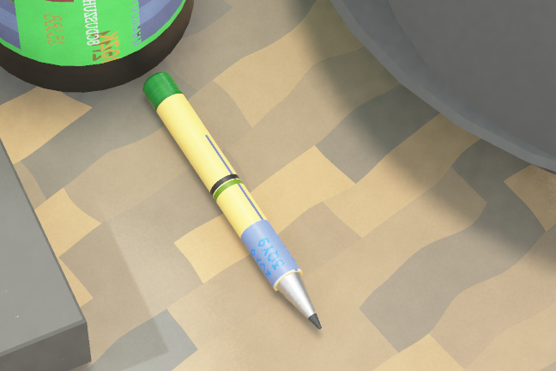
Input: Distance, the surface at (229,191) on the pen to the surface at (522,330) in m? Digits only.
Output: 0.09
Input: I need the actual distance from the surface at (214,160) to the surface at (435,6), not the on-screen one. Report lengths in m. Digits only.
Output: 0.083
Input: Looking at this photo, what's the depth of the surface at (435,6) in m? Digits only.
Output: 0.884
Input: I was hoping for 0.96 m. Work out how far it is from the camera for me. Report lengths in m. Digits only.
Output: 0.884
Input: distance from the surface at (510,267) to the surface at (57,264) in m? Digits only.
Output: 0.127
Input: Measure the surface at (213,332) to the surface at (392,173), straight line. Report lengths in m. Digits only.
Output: 0.071
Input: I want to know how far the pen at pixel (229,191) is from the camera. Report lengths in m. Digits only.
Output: 0.849
